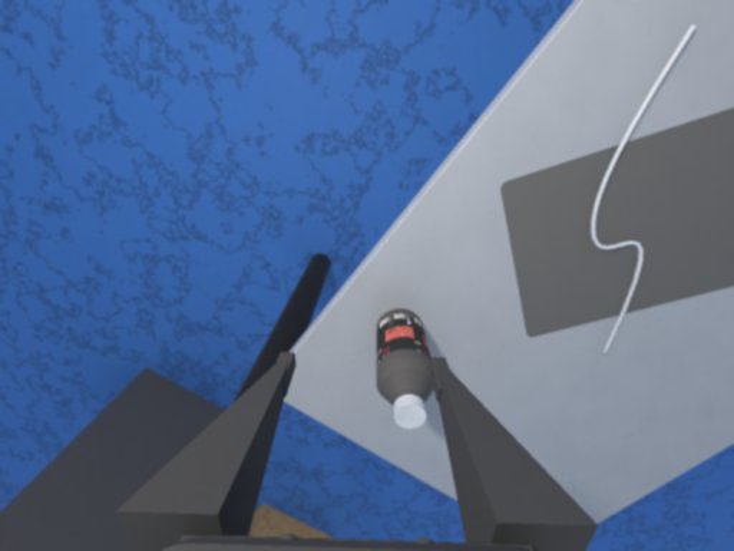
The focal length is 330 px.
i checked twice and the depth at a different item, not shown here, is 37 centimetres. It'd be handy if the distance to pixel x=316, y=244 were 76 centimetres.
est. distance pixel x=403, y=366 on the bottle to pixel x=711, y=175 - 40 centimetres
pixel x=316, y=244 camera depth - 138 centimetres
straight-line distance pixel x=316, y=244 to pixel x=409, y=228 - 102 centimetres
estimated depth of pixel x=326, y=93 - 117 centimetres
